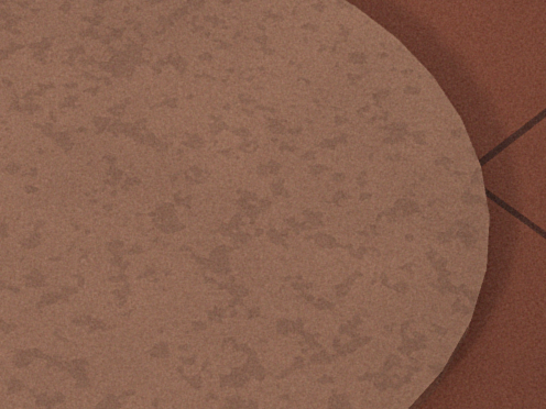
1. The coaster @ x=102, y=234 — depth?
About 197 mm.
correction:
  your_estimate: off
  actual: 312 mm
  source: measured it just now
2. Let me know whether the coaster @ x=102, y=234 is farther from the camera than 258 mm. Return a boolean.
True
